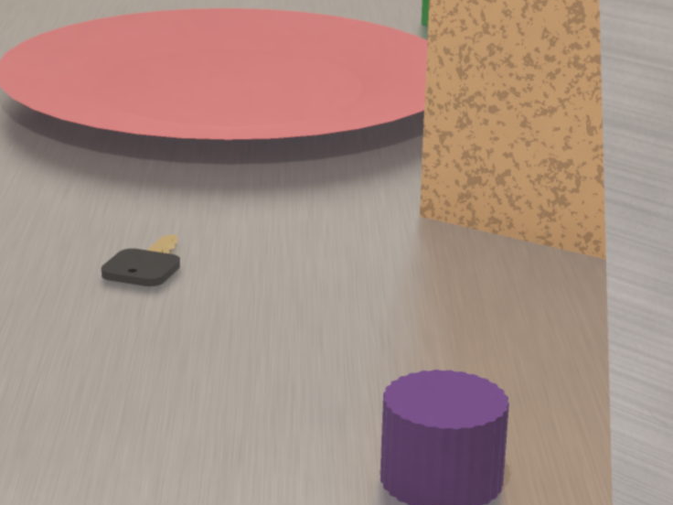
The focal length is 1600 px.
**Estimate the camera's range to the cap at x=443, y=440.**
It's 49.1 centimeters away.

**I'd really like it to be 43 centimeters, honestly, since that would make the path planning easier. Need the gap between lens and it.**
Looks like 49.1 centimeters.

